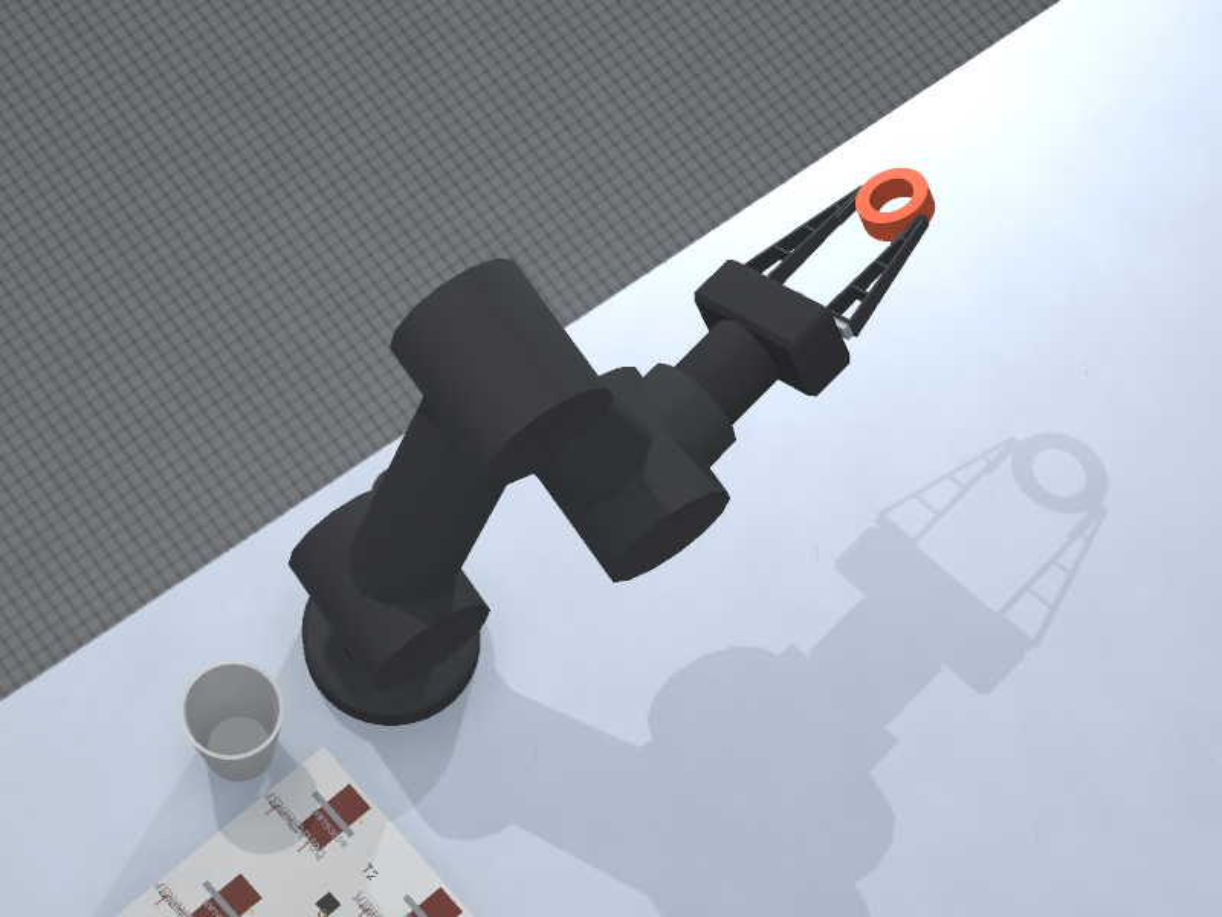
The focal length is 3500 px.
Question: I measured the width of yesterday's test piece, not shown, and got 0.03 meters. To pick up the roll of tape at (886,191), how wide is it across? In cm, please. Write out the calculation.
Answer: Depth ≈ 242.0 cm
Opposite edges: (860, 219), (927, 185)
Size in pixels = √((927 - 860)² + (219 - 185)²) = 75 px
Actual size = depth · size in pixels / focal length = 242.0 · 75 / 3500 = 5.2 cm
